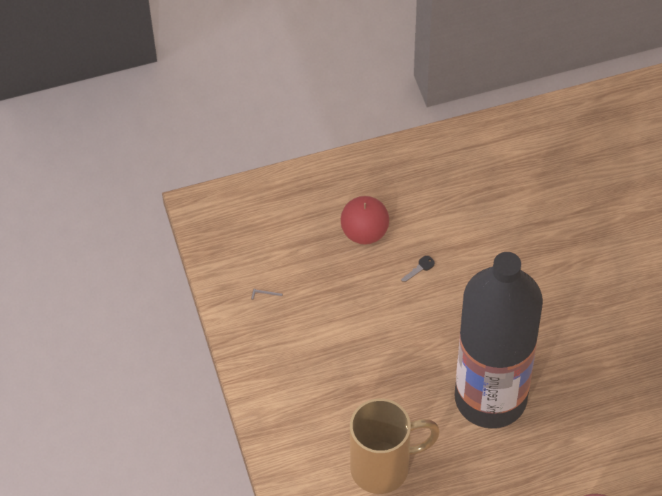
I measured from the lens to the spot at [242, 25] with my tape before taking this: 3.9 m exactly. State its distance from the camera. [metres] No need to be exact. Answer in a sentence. I'll go with the given 3.9 m.
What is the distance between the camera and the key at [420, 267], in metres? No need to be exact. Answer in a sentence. The camera is 2.5 m from the key at [420, 267].
